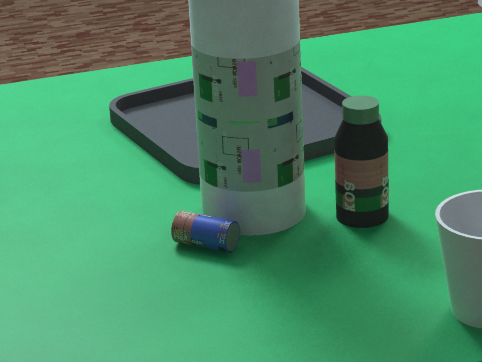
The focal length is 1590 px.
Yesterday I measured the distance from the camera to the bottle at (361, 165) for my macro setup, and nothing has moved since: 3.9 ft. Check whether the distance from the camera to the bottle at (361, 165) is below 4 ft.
yes
